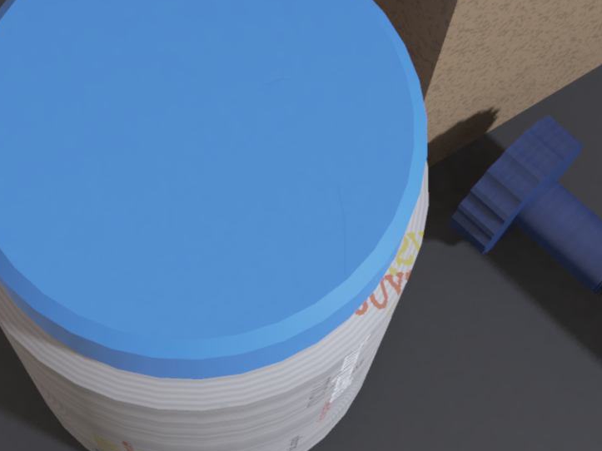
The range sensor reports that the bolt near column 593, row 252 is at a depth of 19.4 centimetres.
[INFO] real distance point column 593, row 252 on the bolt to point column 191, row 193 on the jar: 8.2 centimetres
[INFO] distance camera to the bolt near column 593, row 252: 19.4 centimetres
